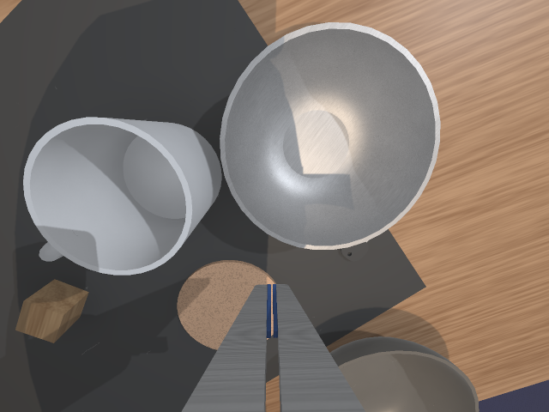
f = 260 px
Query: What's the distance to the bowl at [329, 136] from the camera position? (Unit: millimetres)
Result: About 200 mm
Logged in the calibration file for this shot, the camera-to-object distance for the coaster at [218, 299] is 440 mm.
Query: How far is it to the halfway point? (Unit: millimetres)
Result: 220 mm
